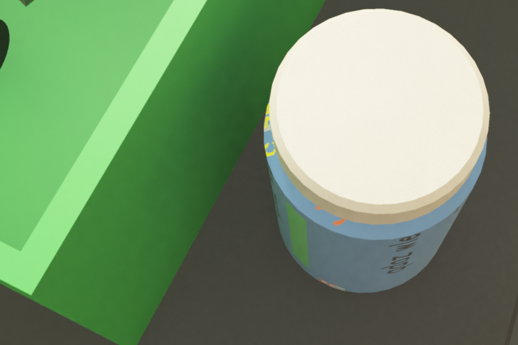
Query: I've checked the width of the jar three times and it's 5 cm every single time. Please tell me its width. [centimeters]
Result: 5 cm.
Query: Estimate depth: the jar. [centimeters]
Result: About 19 cm.
